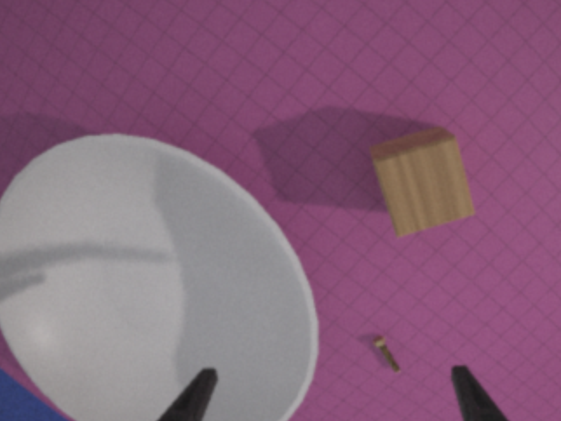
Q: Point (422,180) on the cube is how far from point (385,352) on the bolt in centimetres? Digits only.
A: 10.7
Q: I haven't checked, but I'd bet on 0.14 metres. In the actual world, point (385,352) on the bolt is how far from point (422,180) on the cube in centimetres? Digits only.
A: 10.7
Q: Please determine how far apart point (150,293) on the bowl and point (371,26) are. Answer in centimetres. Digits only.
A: 17.6
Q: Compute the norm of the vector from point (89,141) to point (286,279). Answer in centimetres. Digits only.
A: 10.4
